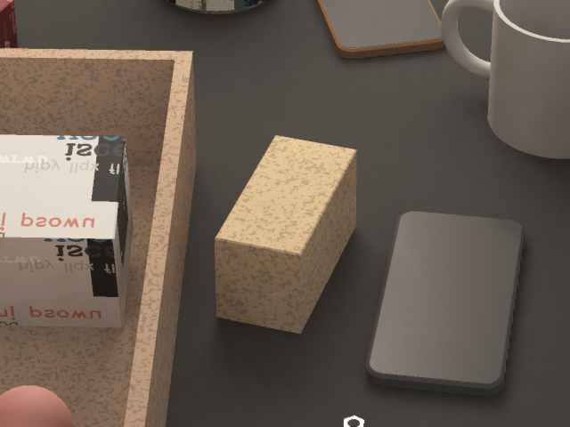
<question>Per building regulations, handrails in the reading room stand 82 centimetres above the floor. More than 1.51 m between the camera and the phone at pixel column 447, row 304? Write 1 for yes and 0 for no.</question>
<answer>0</answer>
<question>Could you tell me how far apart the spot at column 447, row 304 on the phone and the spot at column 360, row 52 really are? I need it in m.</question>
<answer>0.26 m</answer>
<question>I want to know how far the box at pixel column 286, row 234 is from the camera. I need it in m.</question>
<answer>1.23 m</answer>
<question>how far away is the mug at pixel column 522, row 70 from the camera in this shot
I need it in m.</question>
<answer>1.35 m</answer>
